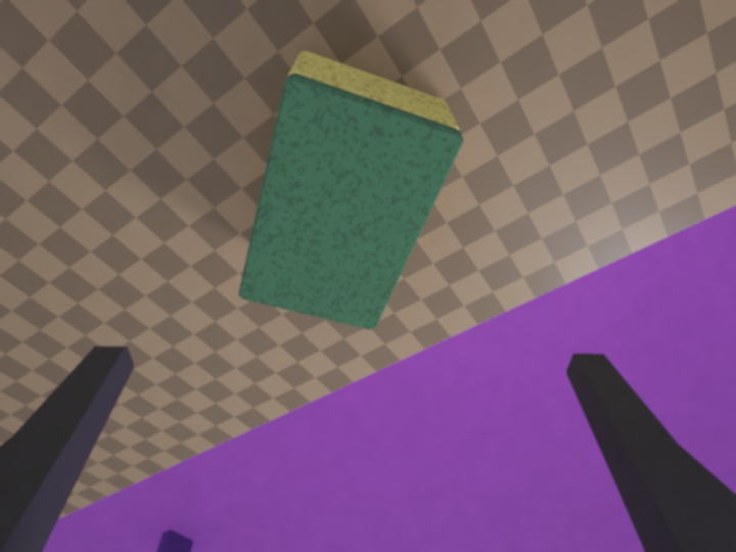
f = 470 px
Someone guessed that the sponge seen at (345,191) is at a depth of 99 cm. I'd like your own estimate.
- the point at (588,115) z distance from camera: 18.8 cm
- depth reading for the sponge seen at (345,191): 16.4 cm
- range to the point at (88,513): 205.7 cm
